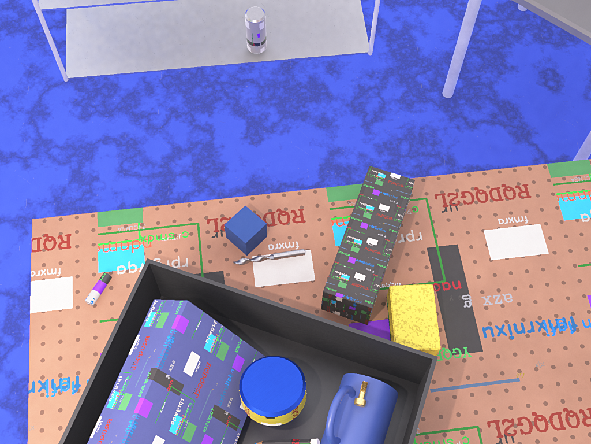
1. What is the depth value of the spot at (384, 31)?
88.9 inches.
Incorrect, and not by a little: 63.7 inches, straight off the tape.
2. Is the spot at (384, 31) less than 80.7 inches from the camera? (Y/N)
Y.
